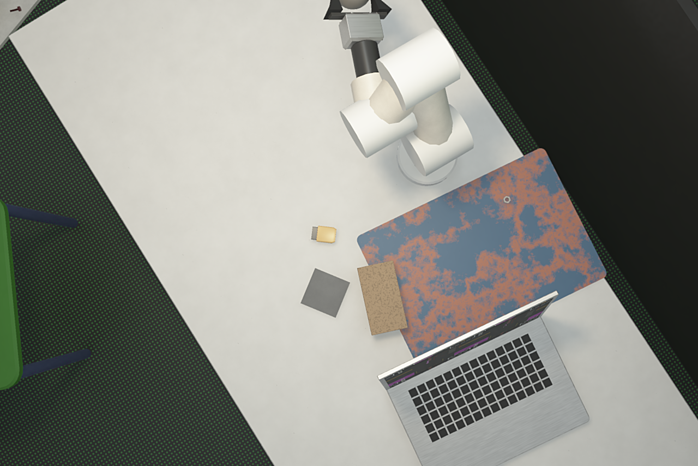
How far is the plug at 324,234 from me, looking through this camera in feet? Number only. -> 4.6
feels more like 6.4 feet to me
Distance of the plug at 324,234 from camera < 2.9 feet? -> No.
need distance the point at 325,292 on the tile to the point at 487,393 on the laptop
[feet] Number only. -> 1.2
